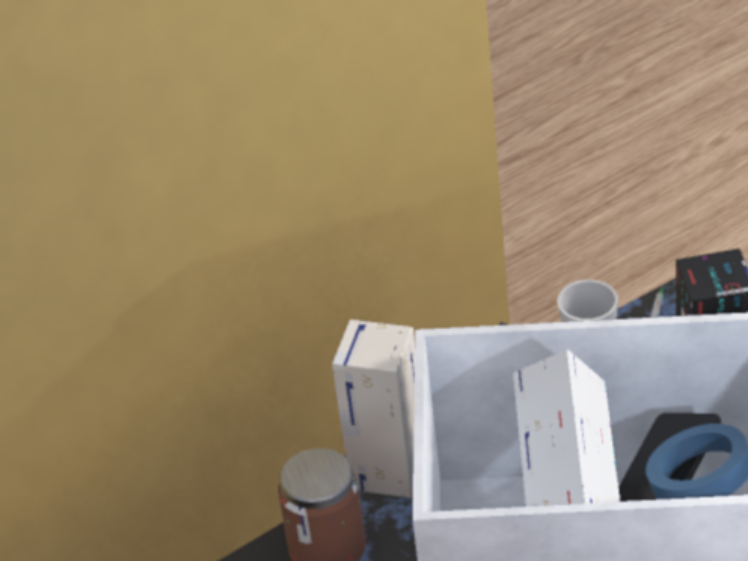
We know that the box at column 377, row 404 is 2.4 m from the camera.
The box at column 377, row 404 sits 2.4 m from the camera.
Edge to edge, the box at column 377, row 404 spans 0.08 m.
